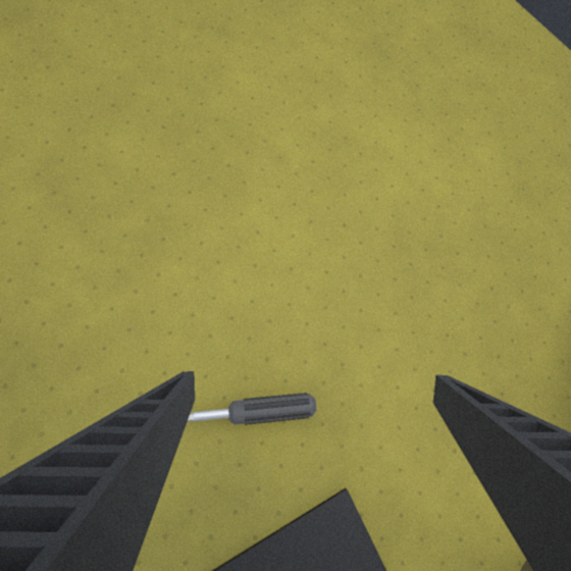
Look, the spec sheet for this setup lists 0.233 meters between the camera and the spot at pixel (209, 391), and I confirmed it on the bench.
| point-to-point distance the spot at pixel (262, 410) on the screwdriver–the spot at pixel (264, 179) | 0.159 meters |
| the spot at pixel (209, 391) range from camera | 0.233 meters |
